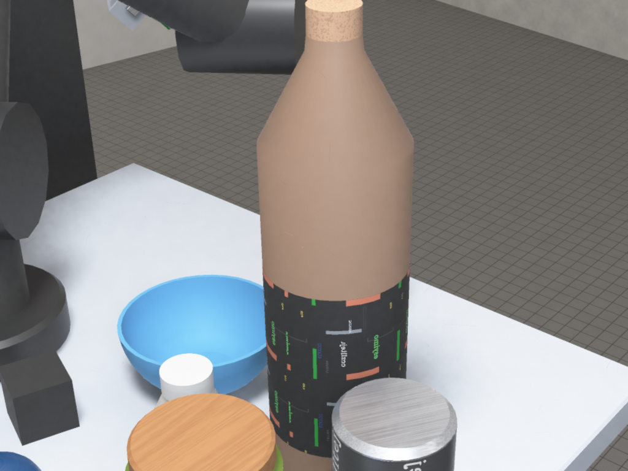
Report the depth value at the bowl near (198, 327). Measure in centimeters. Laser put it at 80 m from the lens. That 80 m doesn't fit this picture. I'd estimate 80cm.
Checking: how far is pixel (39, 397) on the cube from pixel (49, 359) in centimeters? Roughly 4cm.
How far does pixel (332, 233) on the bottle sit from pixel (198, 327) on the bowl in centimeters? Roughly 28cm.
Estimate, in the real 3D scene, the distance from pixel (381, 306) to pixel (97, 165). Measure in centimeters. They're about 258cm apart.
